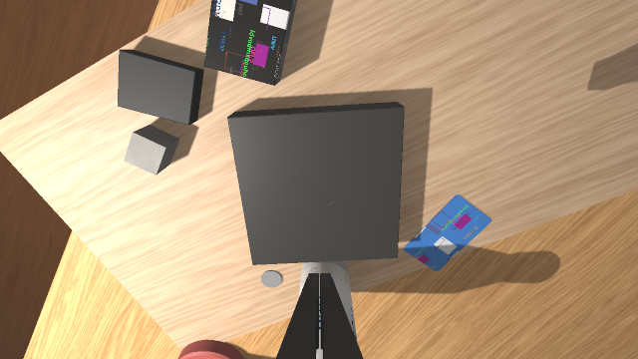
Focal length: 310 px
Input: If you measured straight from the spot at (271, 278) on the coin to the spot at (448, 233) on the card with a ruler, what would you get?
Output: around 20.8 centimeters
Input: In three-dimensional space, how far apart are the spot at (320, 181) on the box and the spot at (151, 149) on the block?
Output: around 15.4 centimeters
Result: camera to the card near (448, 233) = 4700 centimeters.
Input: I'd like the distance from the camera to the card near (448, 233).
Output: About 34.8 centimeters, going by the photo. Is 4700 centimeters a typo?
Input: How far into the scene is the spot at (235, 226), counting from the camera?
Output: around 34.6 centimeters
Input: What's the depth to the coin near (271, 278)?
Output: around 37 centimeters
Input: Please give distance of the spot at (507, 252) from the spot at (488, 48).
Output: around 22.5 centimeters
